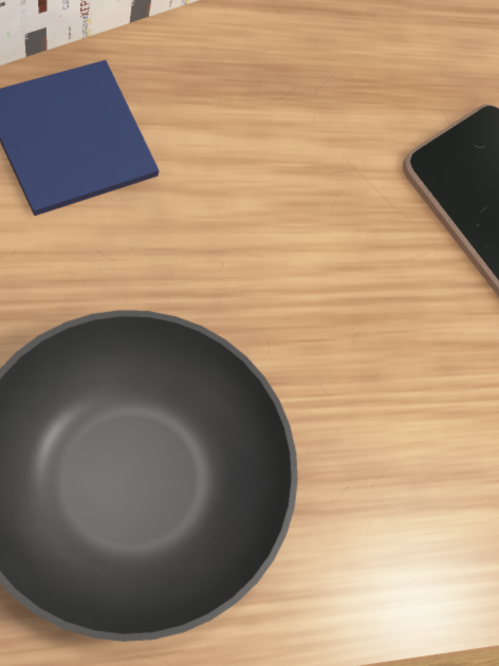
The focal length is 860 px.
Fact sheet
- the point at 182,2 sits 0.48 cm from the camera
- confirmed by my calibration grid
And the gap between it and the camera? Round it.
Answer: I think there's been a mix-up: it looks like 49 cm, not 0.48 cm.
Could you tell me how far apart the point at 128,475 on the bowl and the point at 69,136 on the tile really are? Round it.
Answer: ~17 cm
